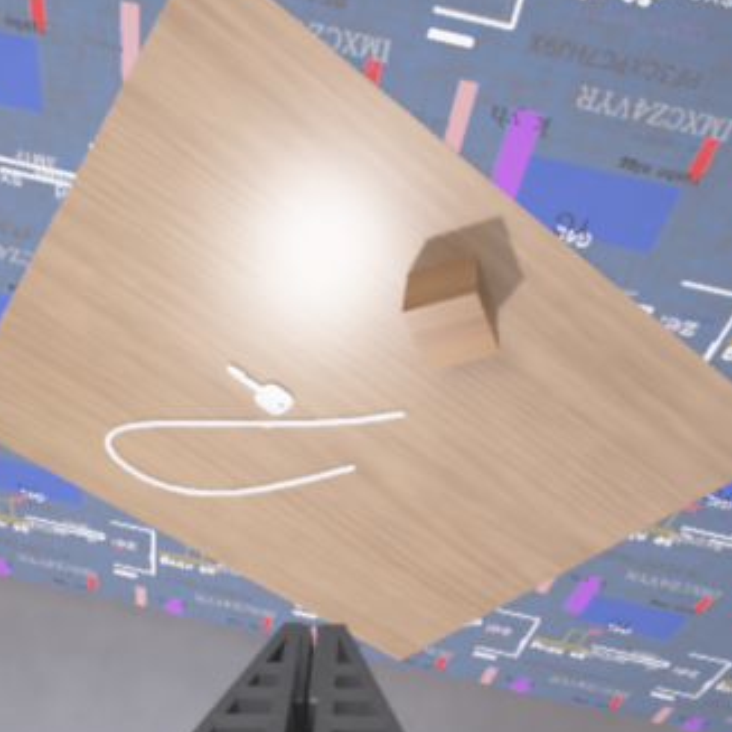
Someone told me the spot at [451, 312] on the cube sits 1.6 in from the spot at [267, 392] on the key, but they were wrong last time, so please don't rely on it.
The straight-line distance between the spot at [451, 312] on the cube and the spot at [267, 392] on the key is 6.8 in.
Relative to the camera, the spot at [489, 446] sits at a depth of 20.3 in.
